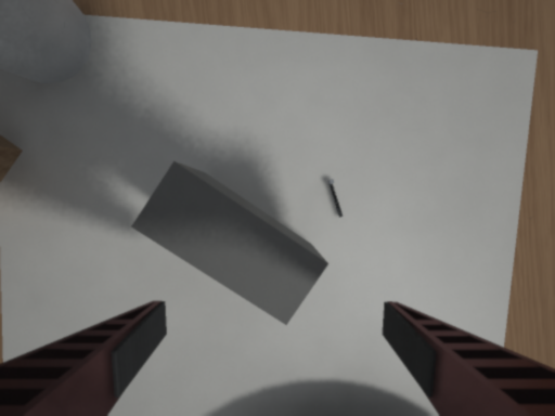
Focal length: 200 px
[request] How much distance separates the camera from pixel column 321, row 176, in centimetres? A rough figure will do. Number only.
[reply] 13
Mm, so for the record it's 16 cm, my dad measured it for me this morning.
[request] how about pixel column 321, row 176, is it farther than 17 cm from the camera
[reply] No.
